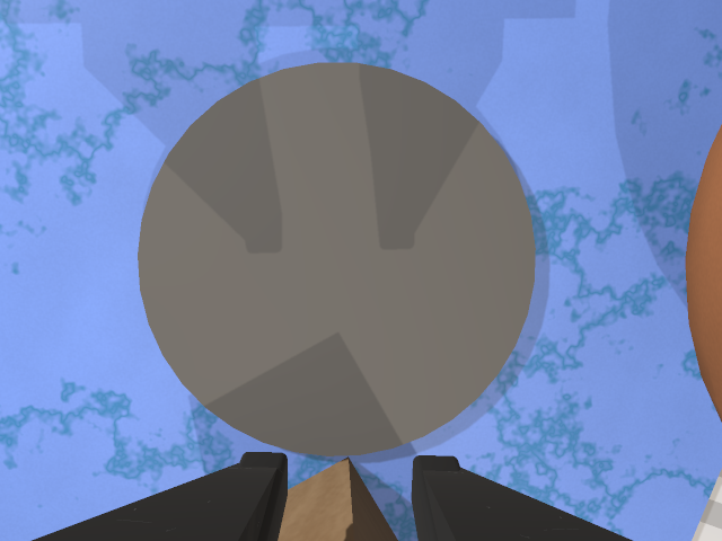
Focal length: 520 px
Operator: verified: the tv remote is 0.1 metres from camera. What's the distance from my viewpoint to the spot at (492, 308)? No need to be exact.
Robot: 0.14 metres
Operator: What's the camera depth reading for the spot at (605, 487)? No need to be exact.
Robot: 0.15 metres
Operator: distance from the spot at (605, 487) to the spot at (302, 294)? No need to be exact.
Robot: 0.1 metres
